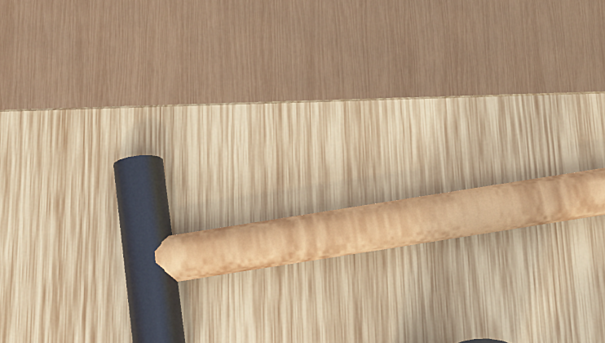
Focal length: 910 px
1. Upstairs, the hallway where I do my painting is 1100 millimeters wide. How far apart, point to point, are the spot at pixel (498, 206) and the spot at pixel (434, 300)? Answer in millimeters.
That's roughly 61 mm.
